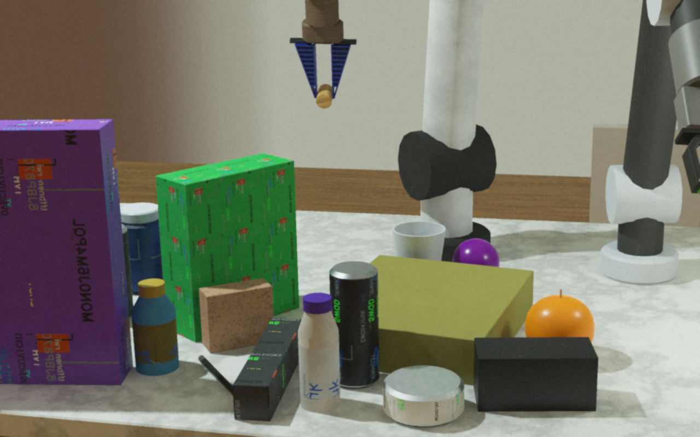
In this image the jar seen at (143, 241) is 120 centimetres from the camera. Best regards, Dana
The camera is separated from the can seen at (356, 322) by 96 centimetres.
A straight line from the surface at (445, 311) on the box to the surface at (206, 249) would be 24 centimetres long.
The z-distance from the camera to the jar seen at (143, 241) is 120 centimetres.
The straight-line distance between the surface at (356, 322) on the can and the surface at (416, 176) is 37 centimetres.
